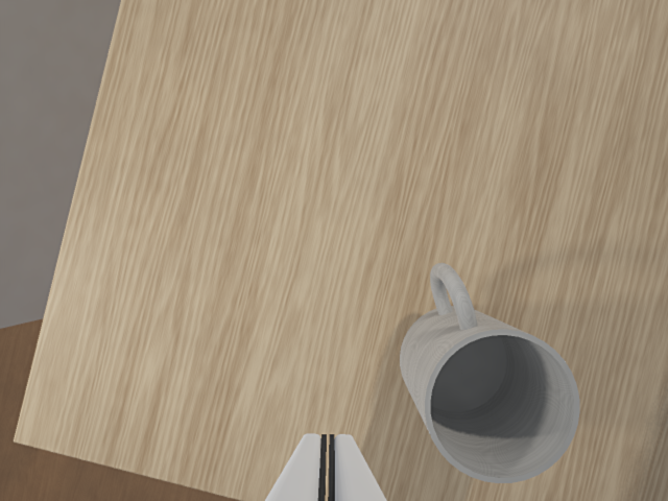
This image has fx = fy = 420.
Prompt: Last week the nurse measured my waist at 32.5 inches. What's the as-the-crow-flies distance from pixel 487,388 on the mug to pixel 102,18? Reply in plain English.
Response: The distance from pixel 487,388 on the mug to pixel 102,18 is 27.5 inches.

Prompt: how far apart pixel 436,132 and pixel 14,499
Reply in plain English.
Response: Straight-line distance, pixel 436,132 to pixel 14,499: 58.8 inches.

